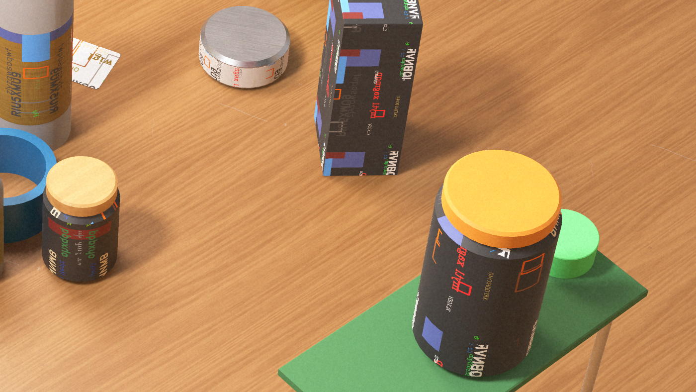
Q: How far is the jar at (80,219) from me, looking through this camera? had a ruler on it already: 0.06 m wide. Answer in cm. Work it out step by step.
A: Physical size = 6.0 cm (from the question)
Opposite edges: (42, 217), (118, 219)
Size in the image = √((118 − 42)² + (219 − 217)²) = 76 px
Focal length ≈ 2340 px
Depth = focal length × physical size ÷ size in the image = 2340 × 6.0 ÷ 76 = 184.7 cm
